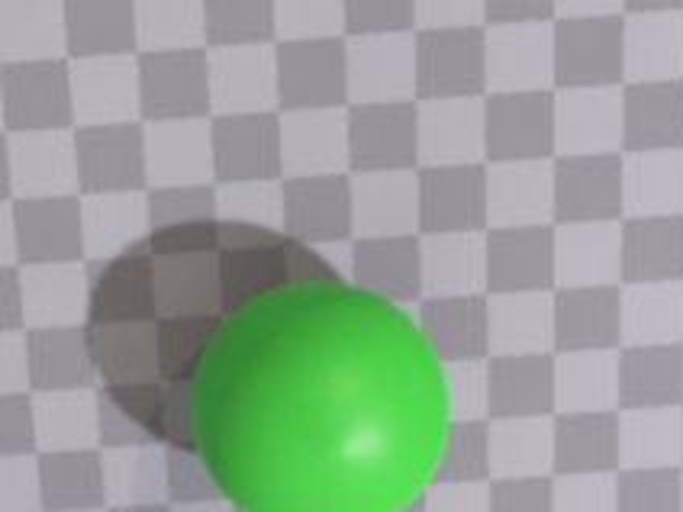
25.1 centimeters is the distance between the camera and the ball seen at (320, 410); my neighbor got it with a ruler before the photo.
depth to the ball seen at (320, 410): 25.1 centimeters
